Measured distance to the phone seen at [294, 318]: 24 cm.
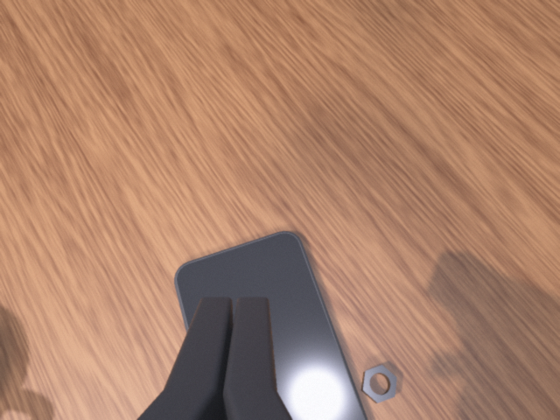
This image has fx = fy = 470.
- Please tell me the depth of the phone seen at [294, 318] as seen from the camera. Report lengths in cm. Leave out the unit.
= 24
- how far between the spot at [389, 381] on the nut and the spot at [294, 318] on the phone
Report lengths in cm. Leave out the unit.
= 5
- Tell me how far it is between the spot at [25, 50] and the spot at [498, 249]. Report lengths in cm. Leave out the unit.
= 33
